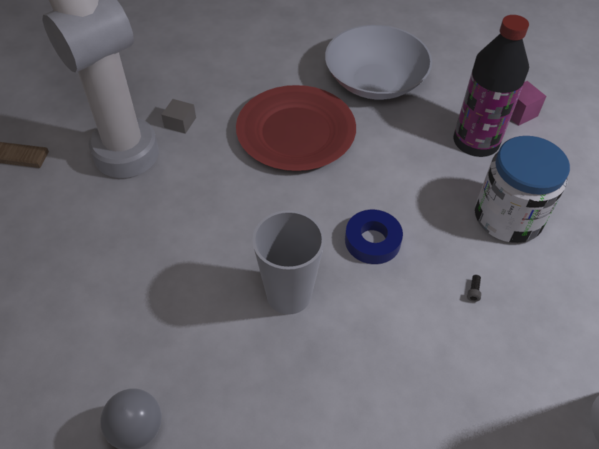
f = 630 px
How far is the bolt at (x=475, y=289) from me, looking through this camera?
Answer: 708 mm
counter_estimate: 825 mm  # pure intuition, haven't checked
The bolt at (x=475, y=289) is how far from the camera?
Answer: 708 mm
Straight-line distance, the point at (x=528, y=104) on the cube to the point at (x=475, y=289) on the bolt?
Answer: 302 mm
